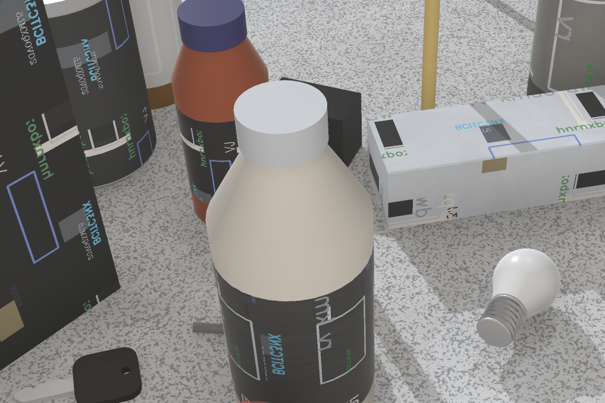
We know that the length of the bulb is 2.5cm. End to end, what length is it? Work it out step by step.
Actual size ≈ 2.5 cm (given)
There's nothing to calculate: the length is 2.5 cm.
